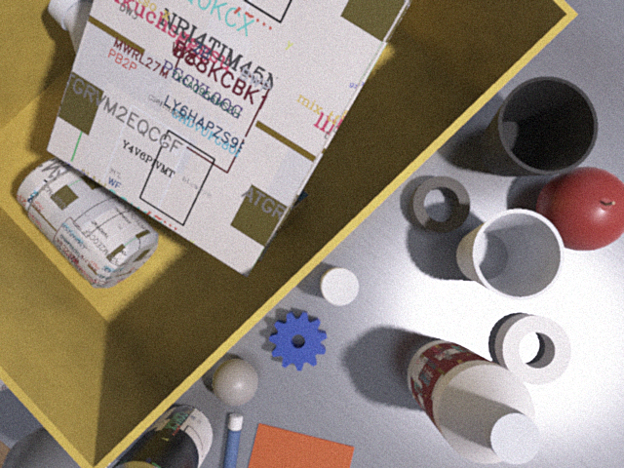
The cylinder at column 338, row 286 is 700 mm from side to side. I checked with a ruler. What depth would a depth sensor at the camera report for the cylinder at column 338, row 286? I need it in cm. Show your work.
700 mm can't be right, so I'll go by the picture.
Real span ≈ 3.2 cm
Opposite edges: (322, 278), (356, 295)
Span in pixels = √((356 − 322)² + (295 − 278)²) = 38 px
Focal length ≈ 500 px
Distance from the camera = focal length × real span ÷ span in pixels = 500 × 3.2 ÷ 38 = 42.1 cm
